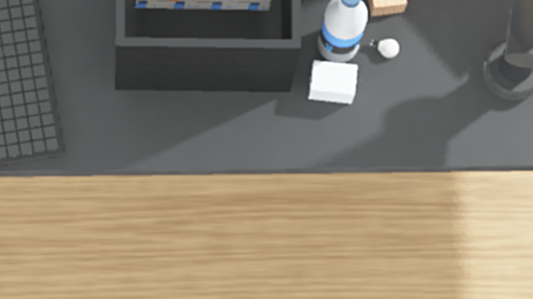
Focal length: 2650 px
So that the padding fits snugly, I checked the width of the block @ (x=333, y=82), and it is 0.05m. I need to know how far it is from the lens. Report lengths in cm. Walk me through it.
True span ≈ 5.0 cm (given)
Opposite edges: (312, 79), (354, 84)
Span in the image = √((354 − 312)² + (84 − 79)²) = 42 px
Distance = focal length × true span ÷ span in the image = 2650 × 5.0 ÷ 42 = 315.5 cm
